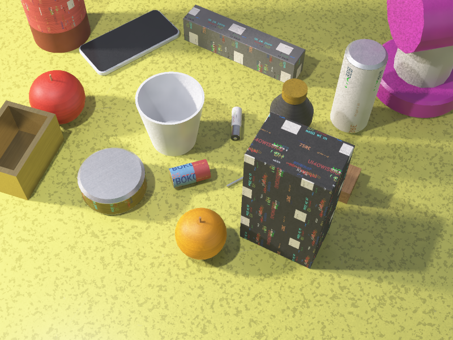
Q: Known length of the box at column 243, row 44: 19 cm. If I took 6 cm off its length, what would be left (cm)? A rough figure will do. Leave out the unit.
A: 13
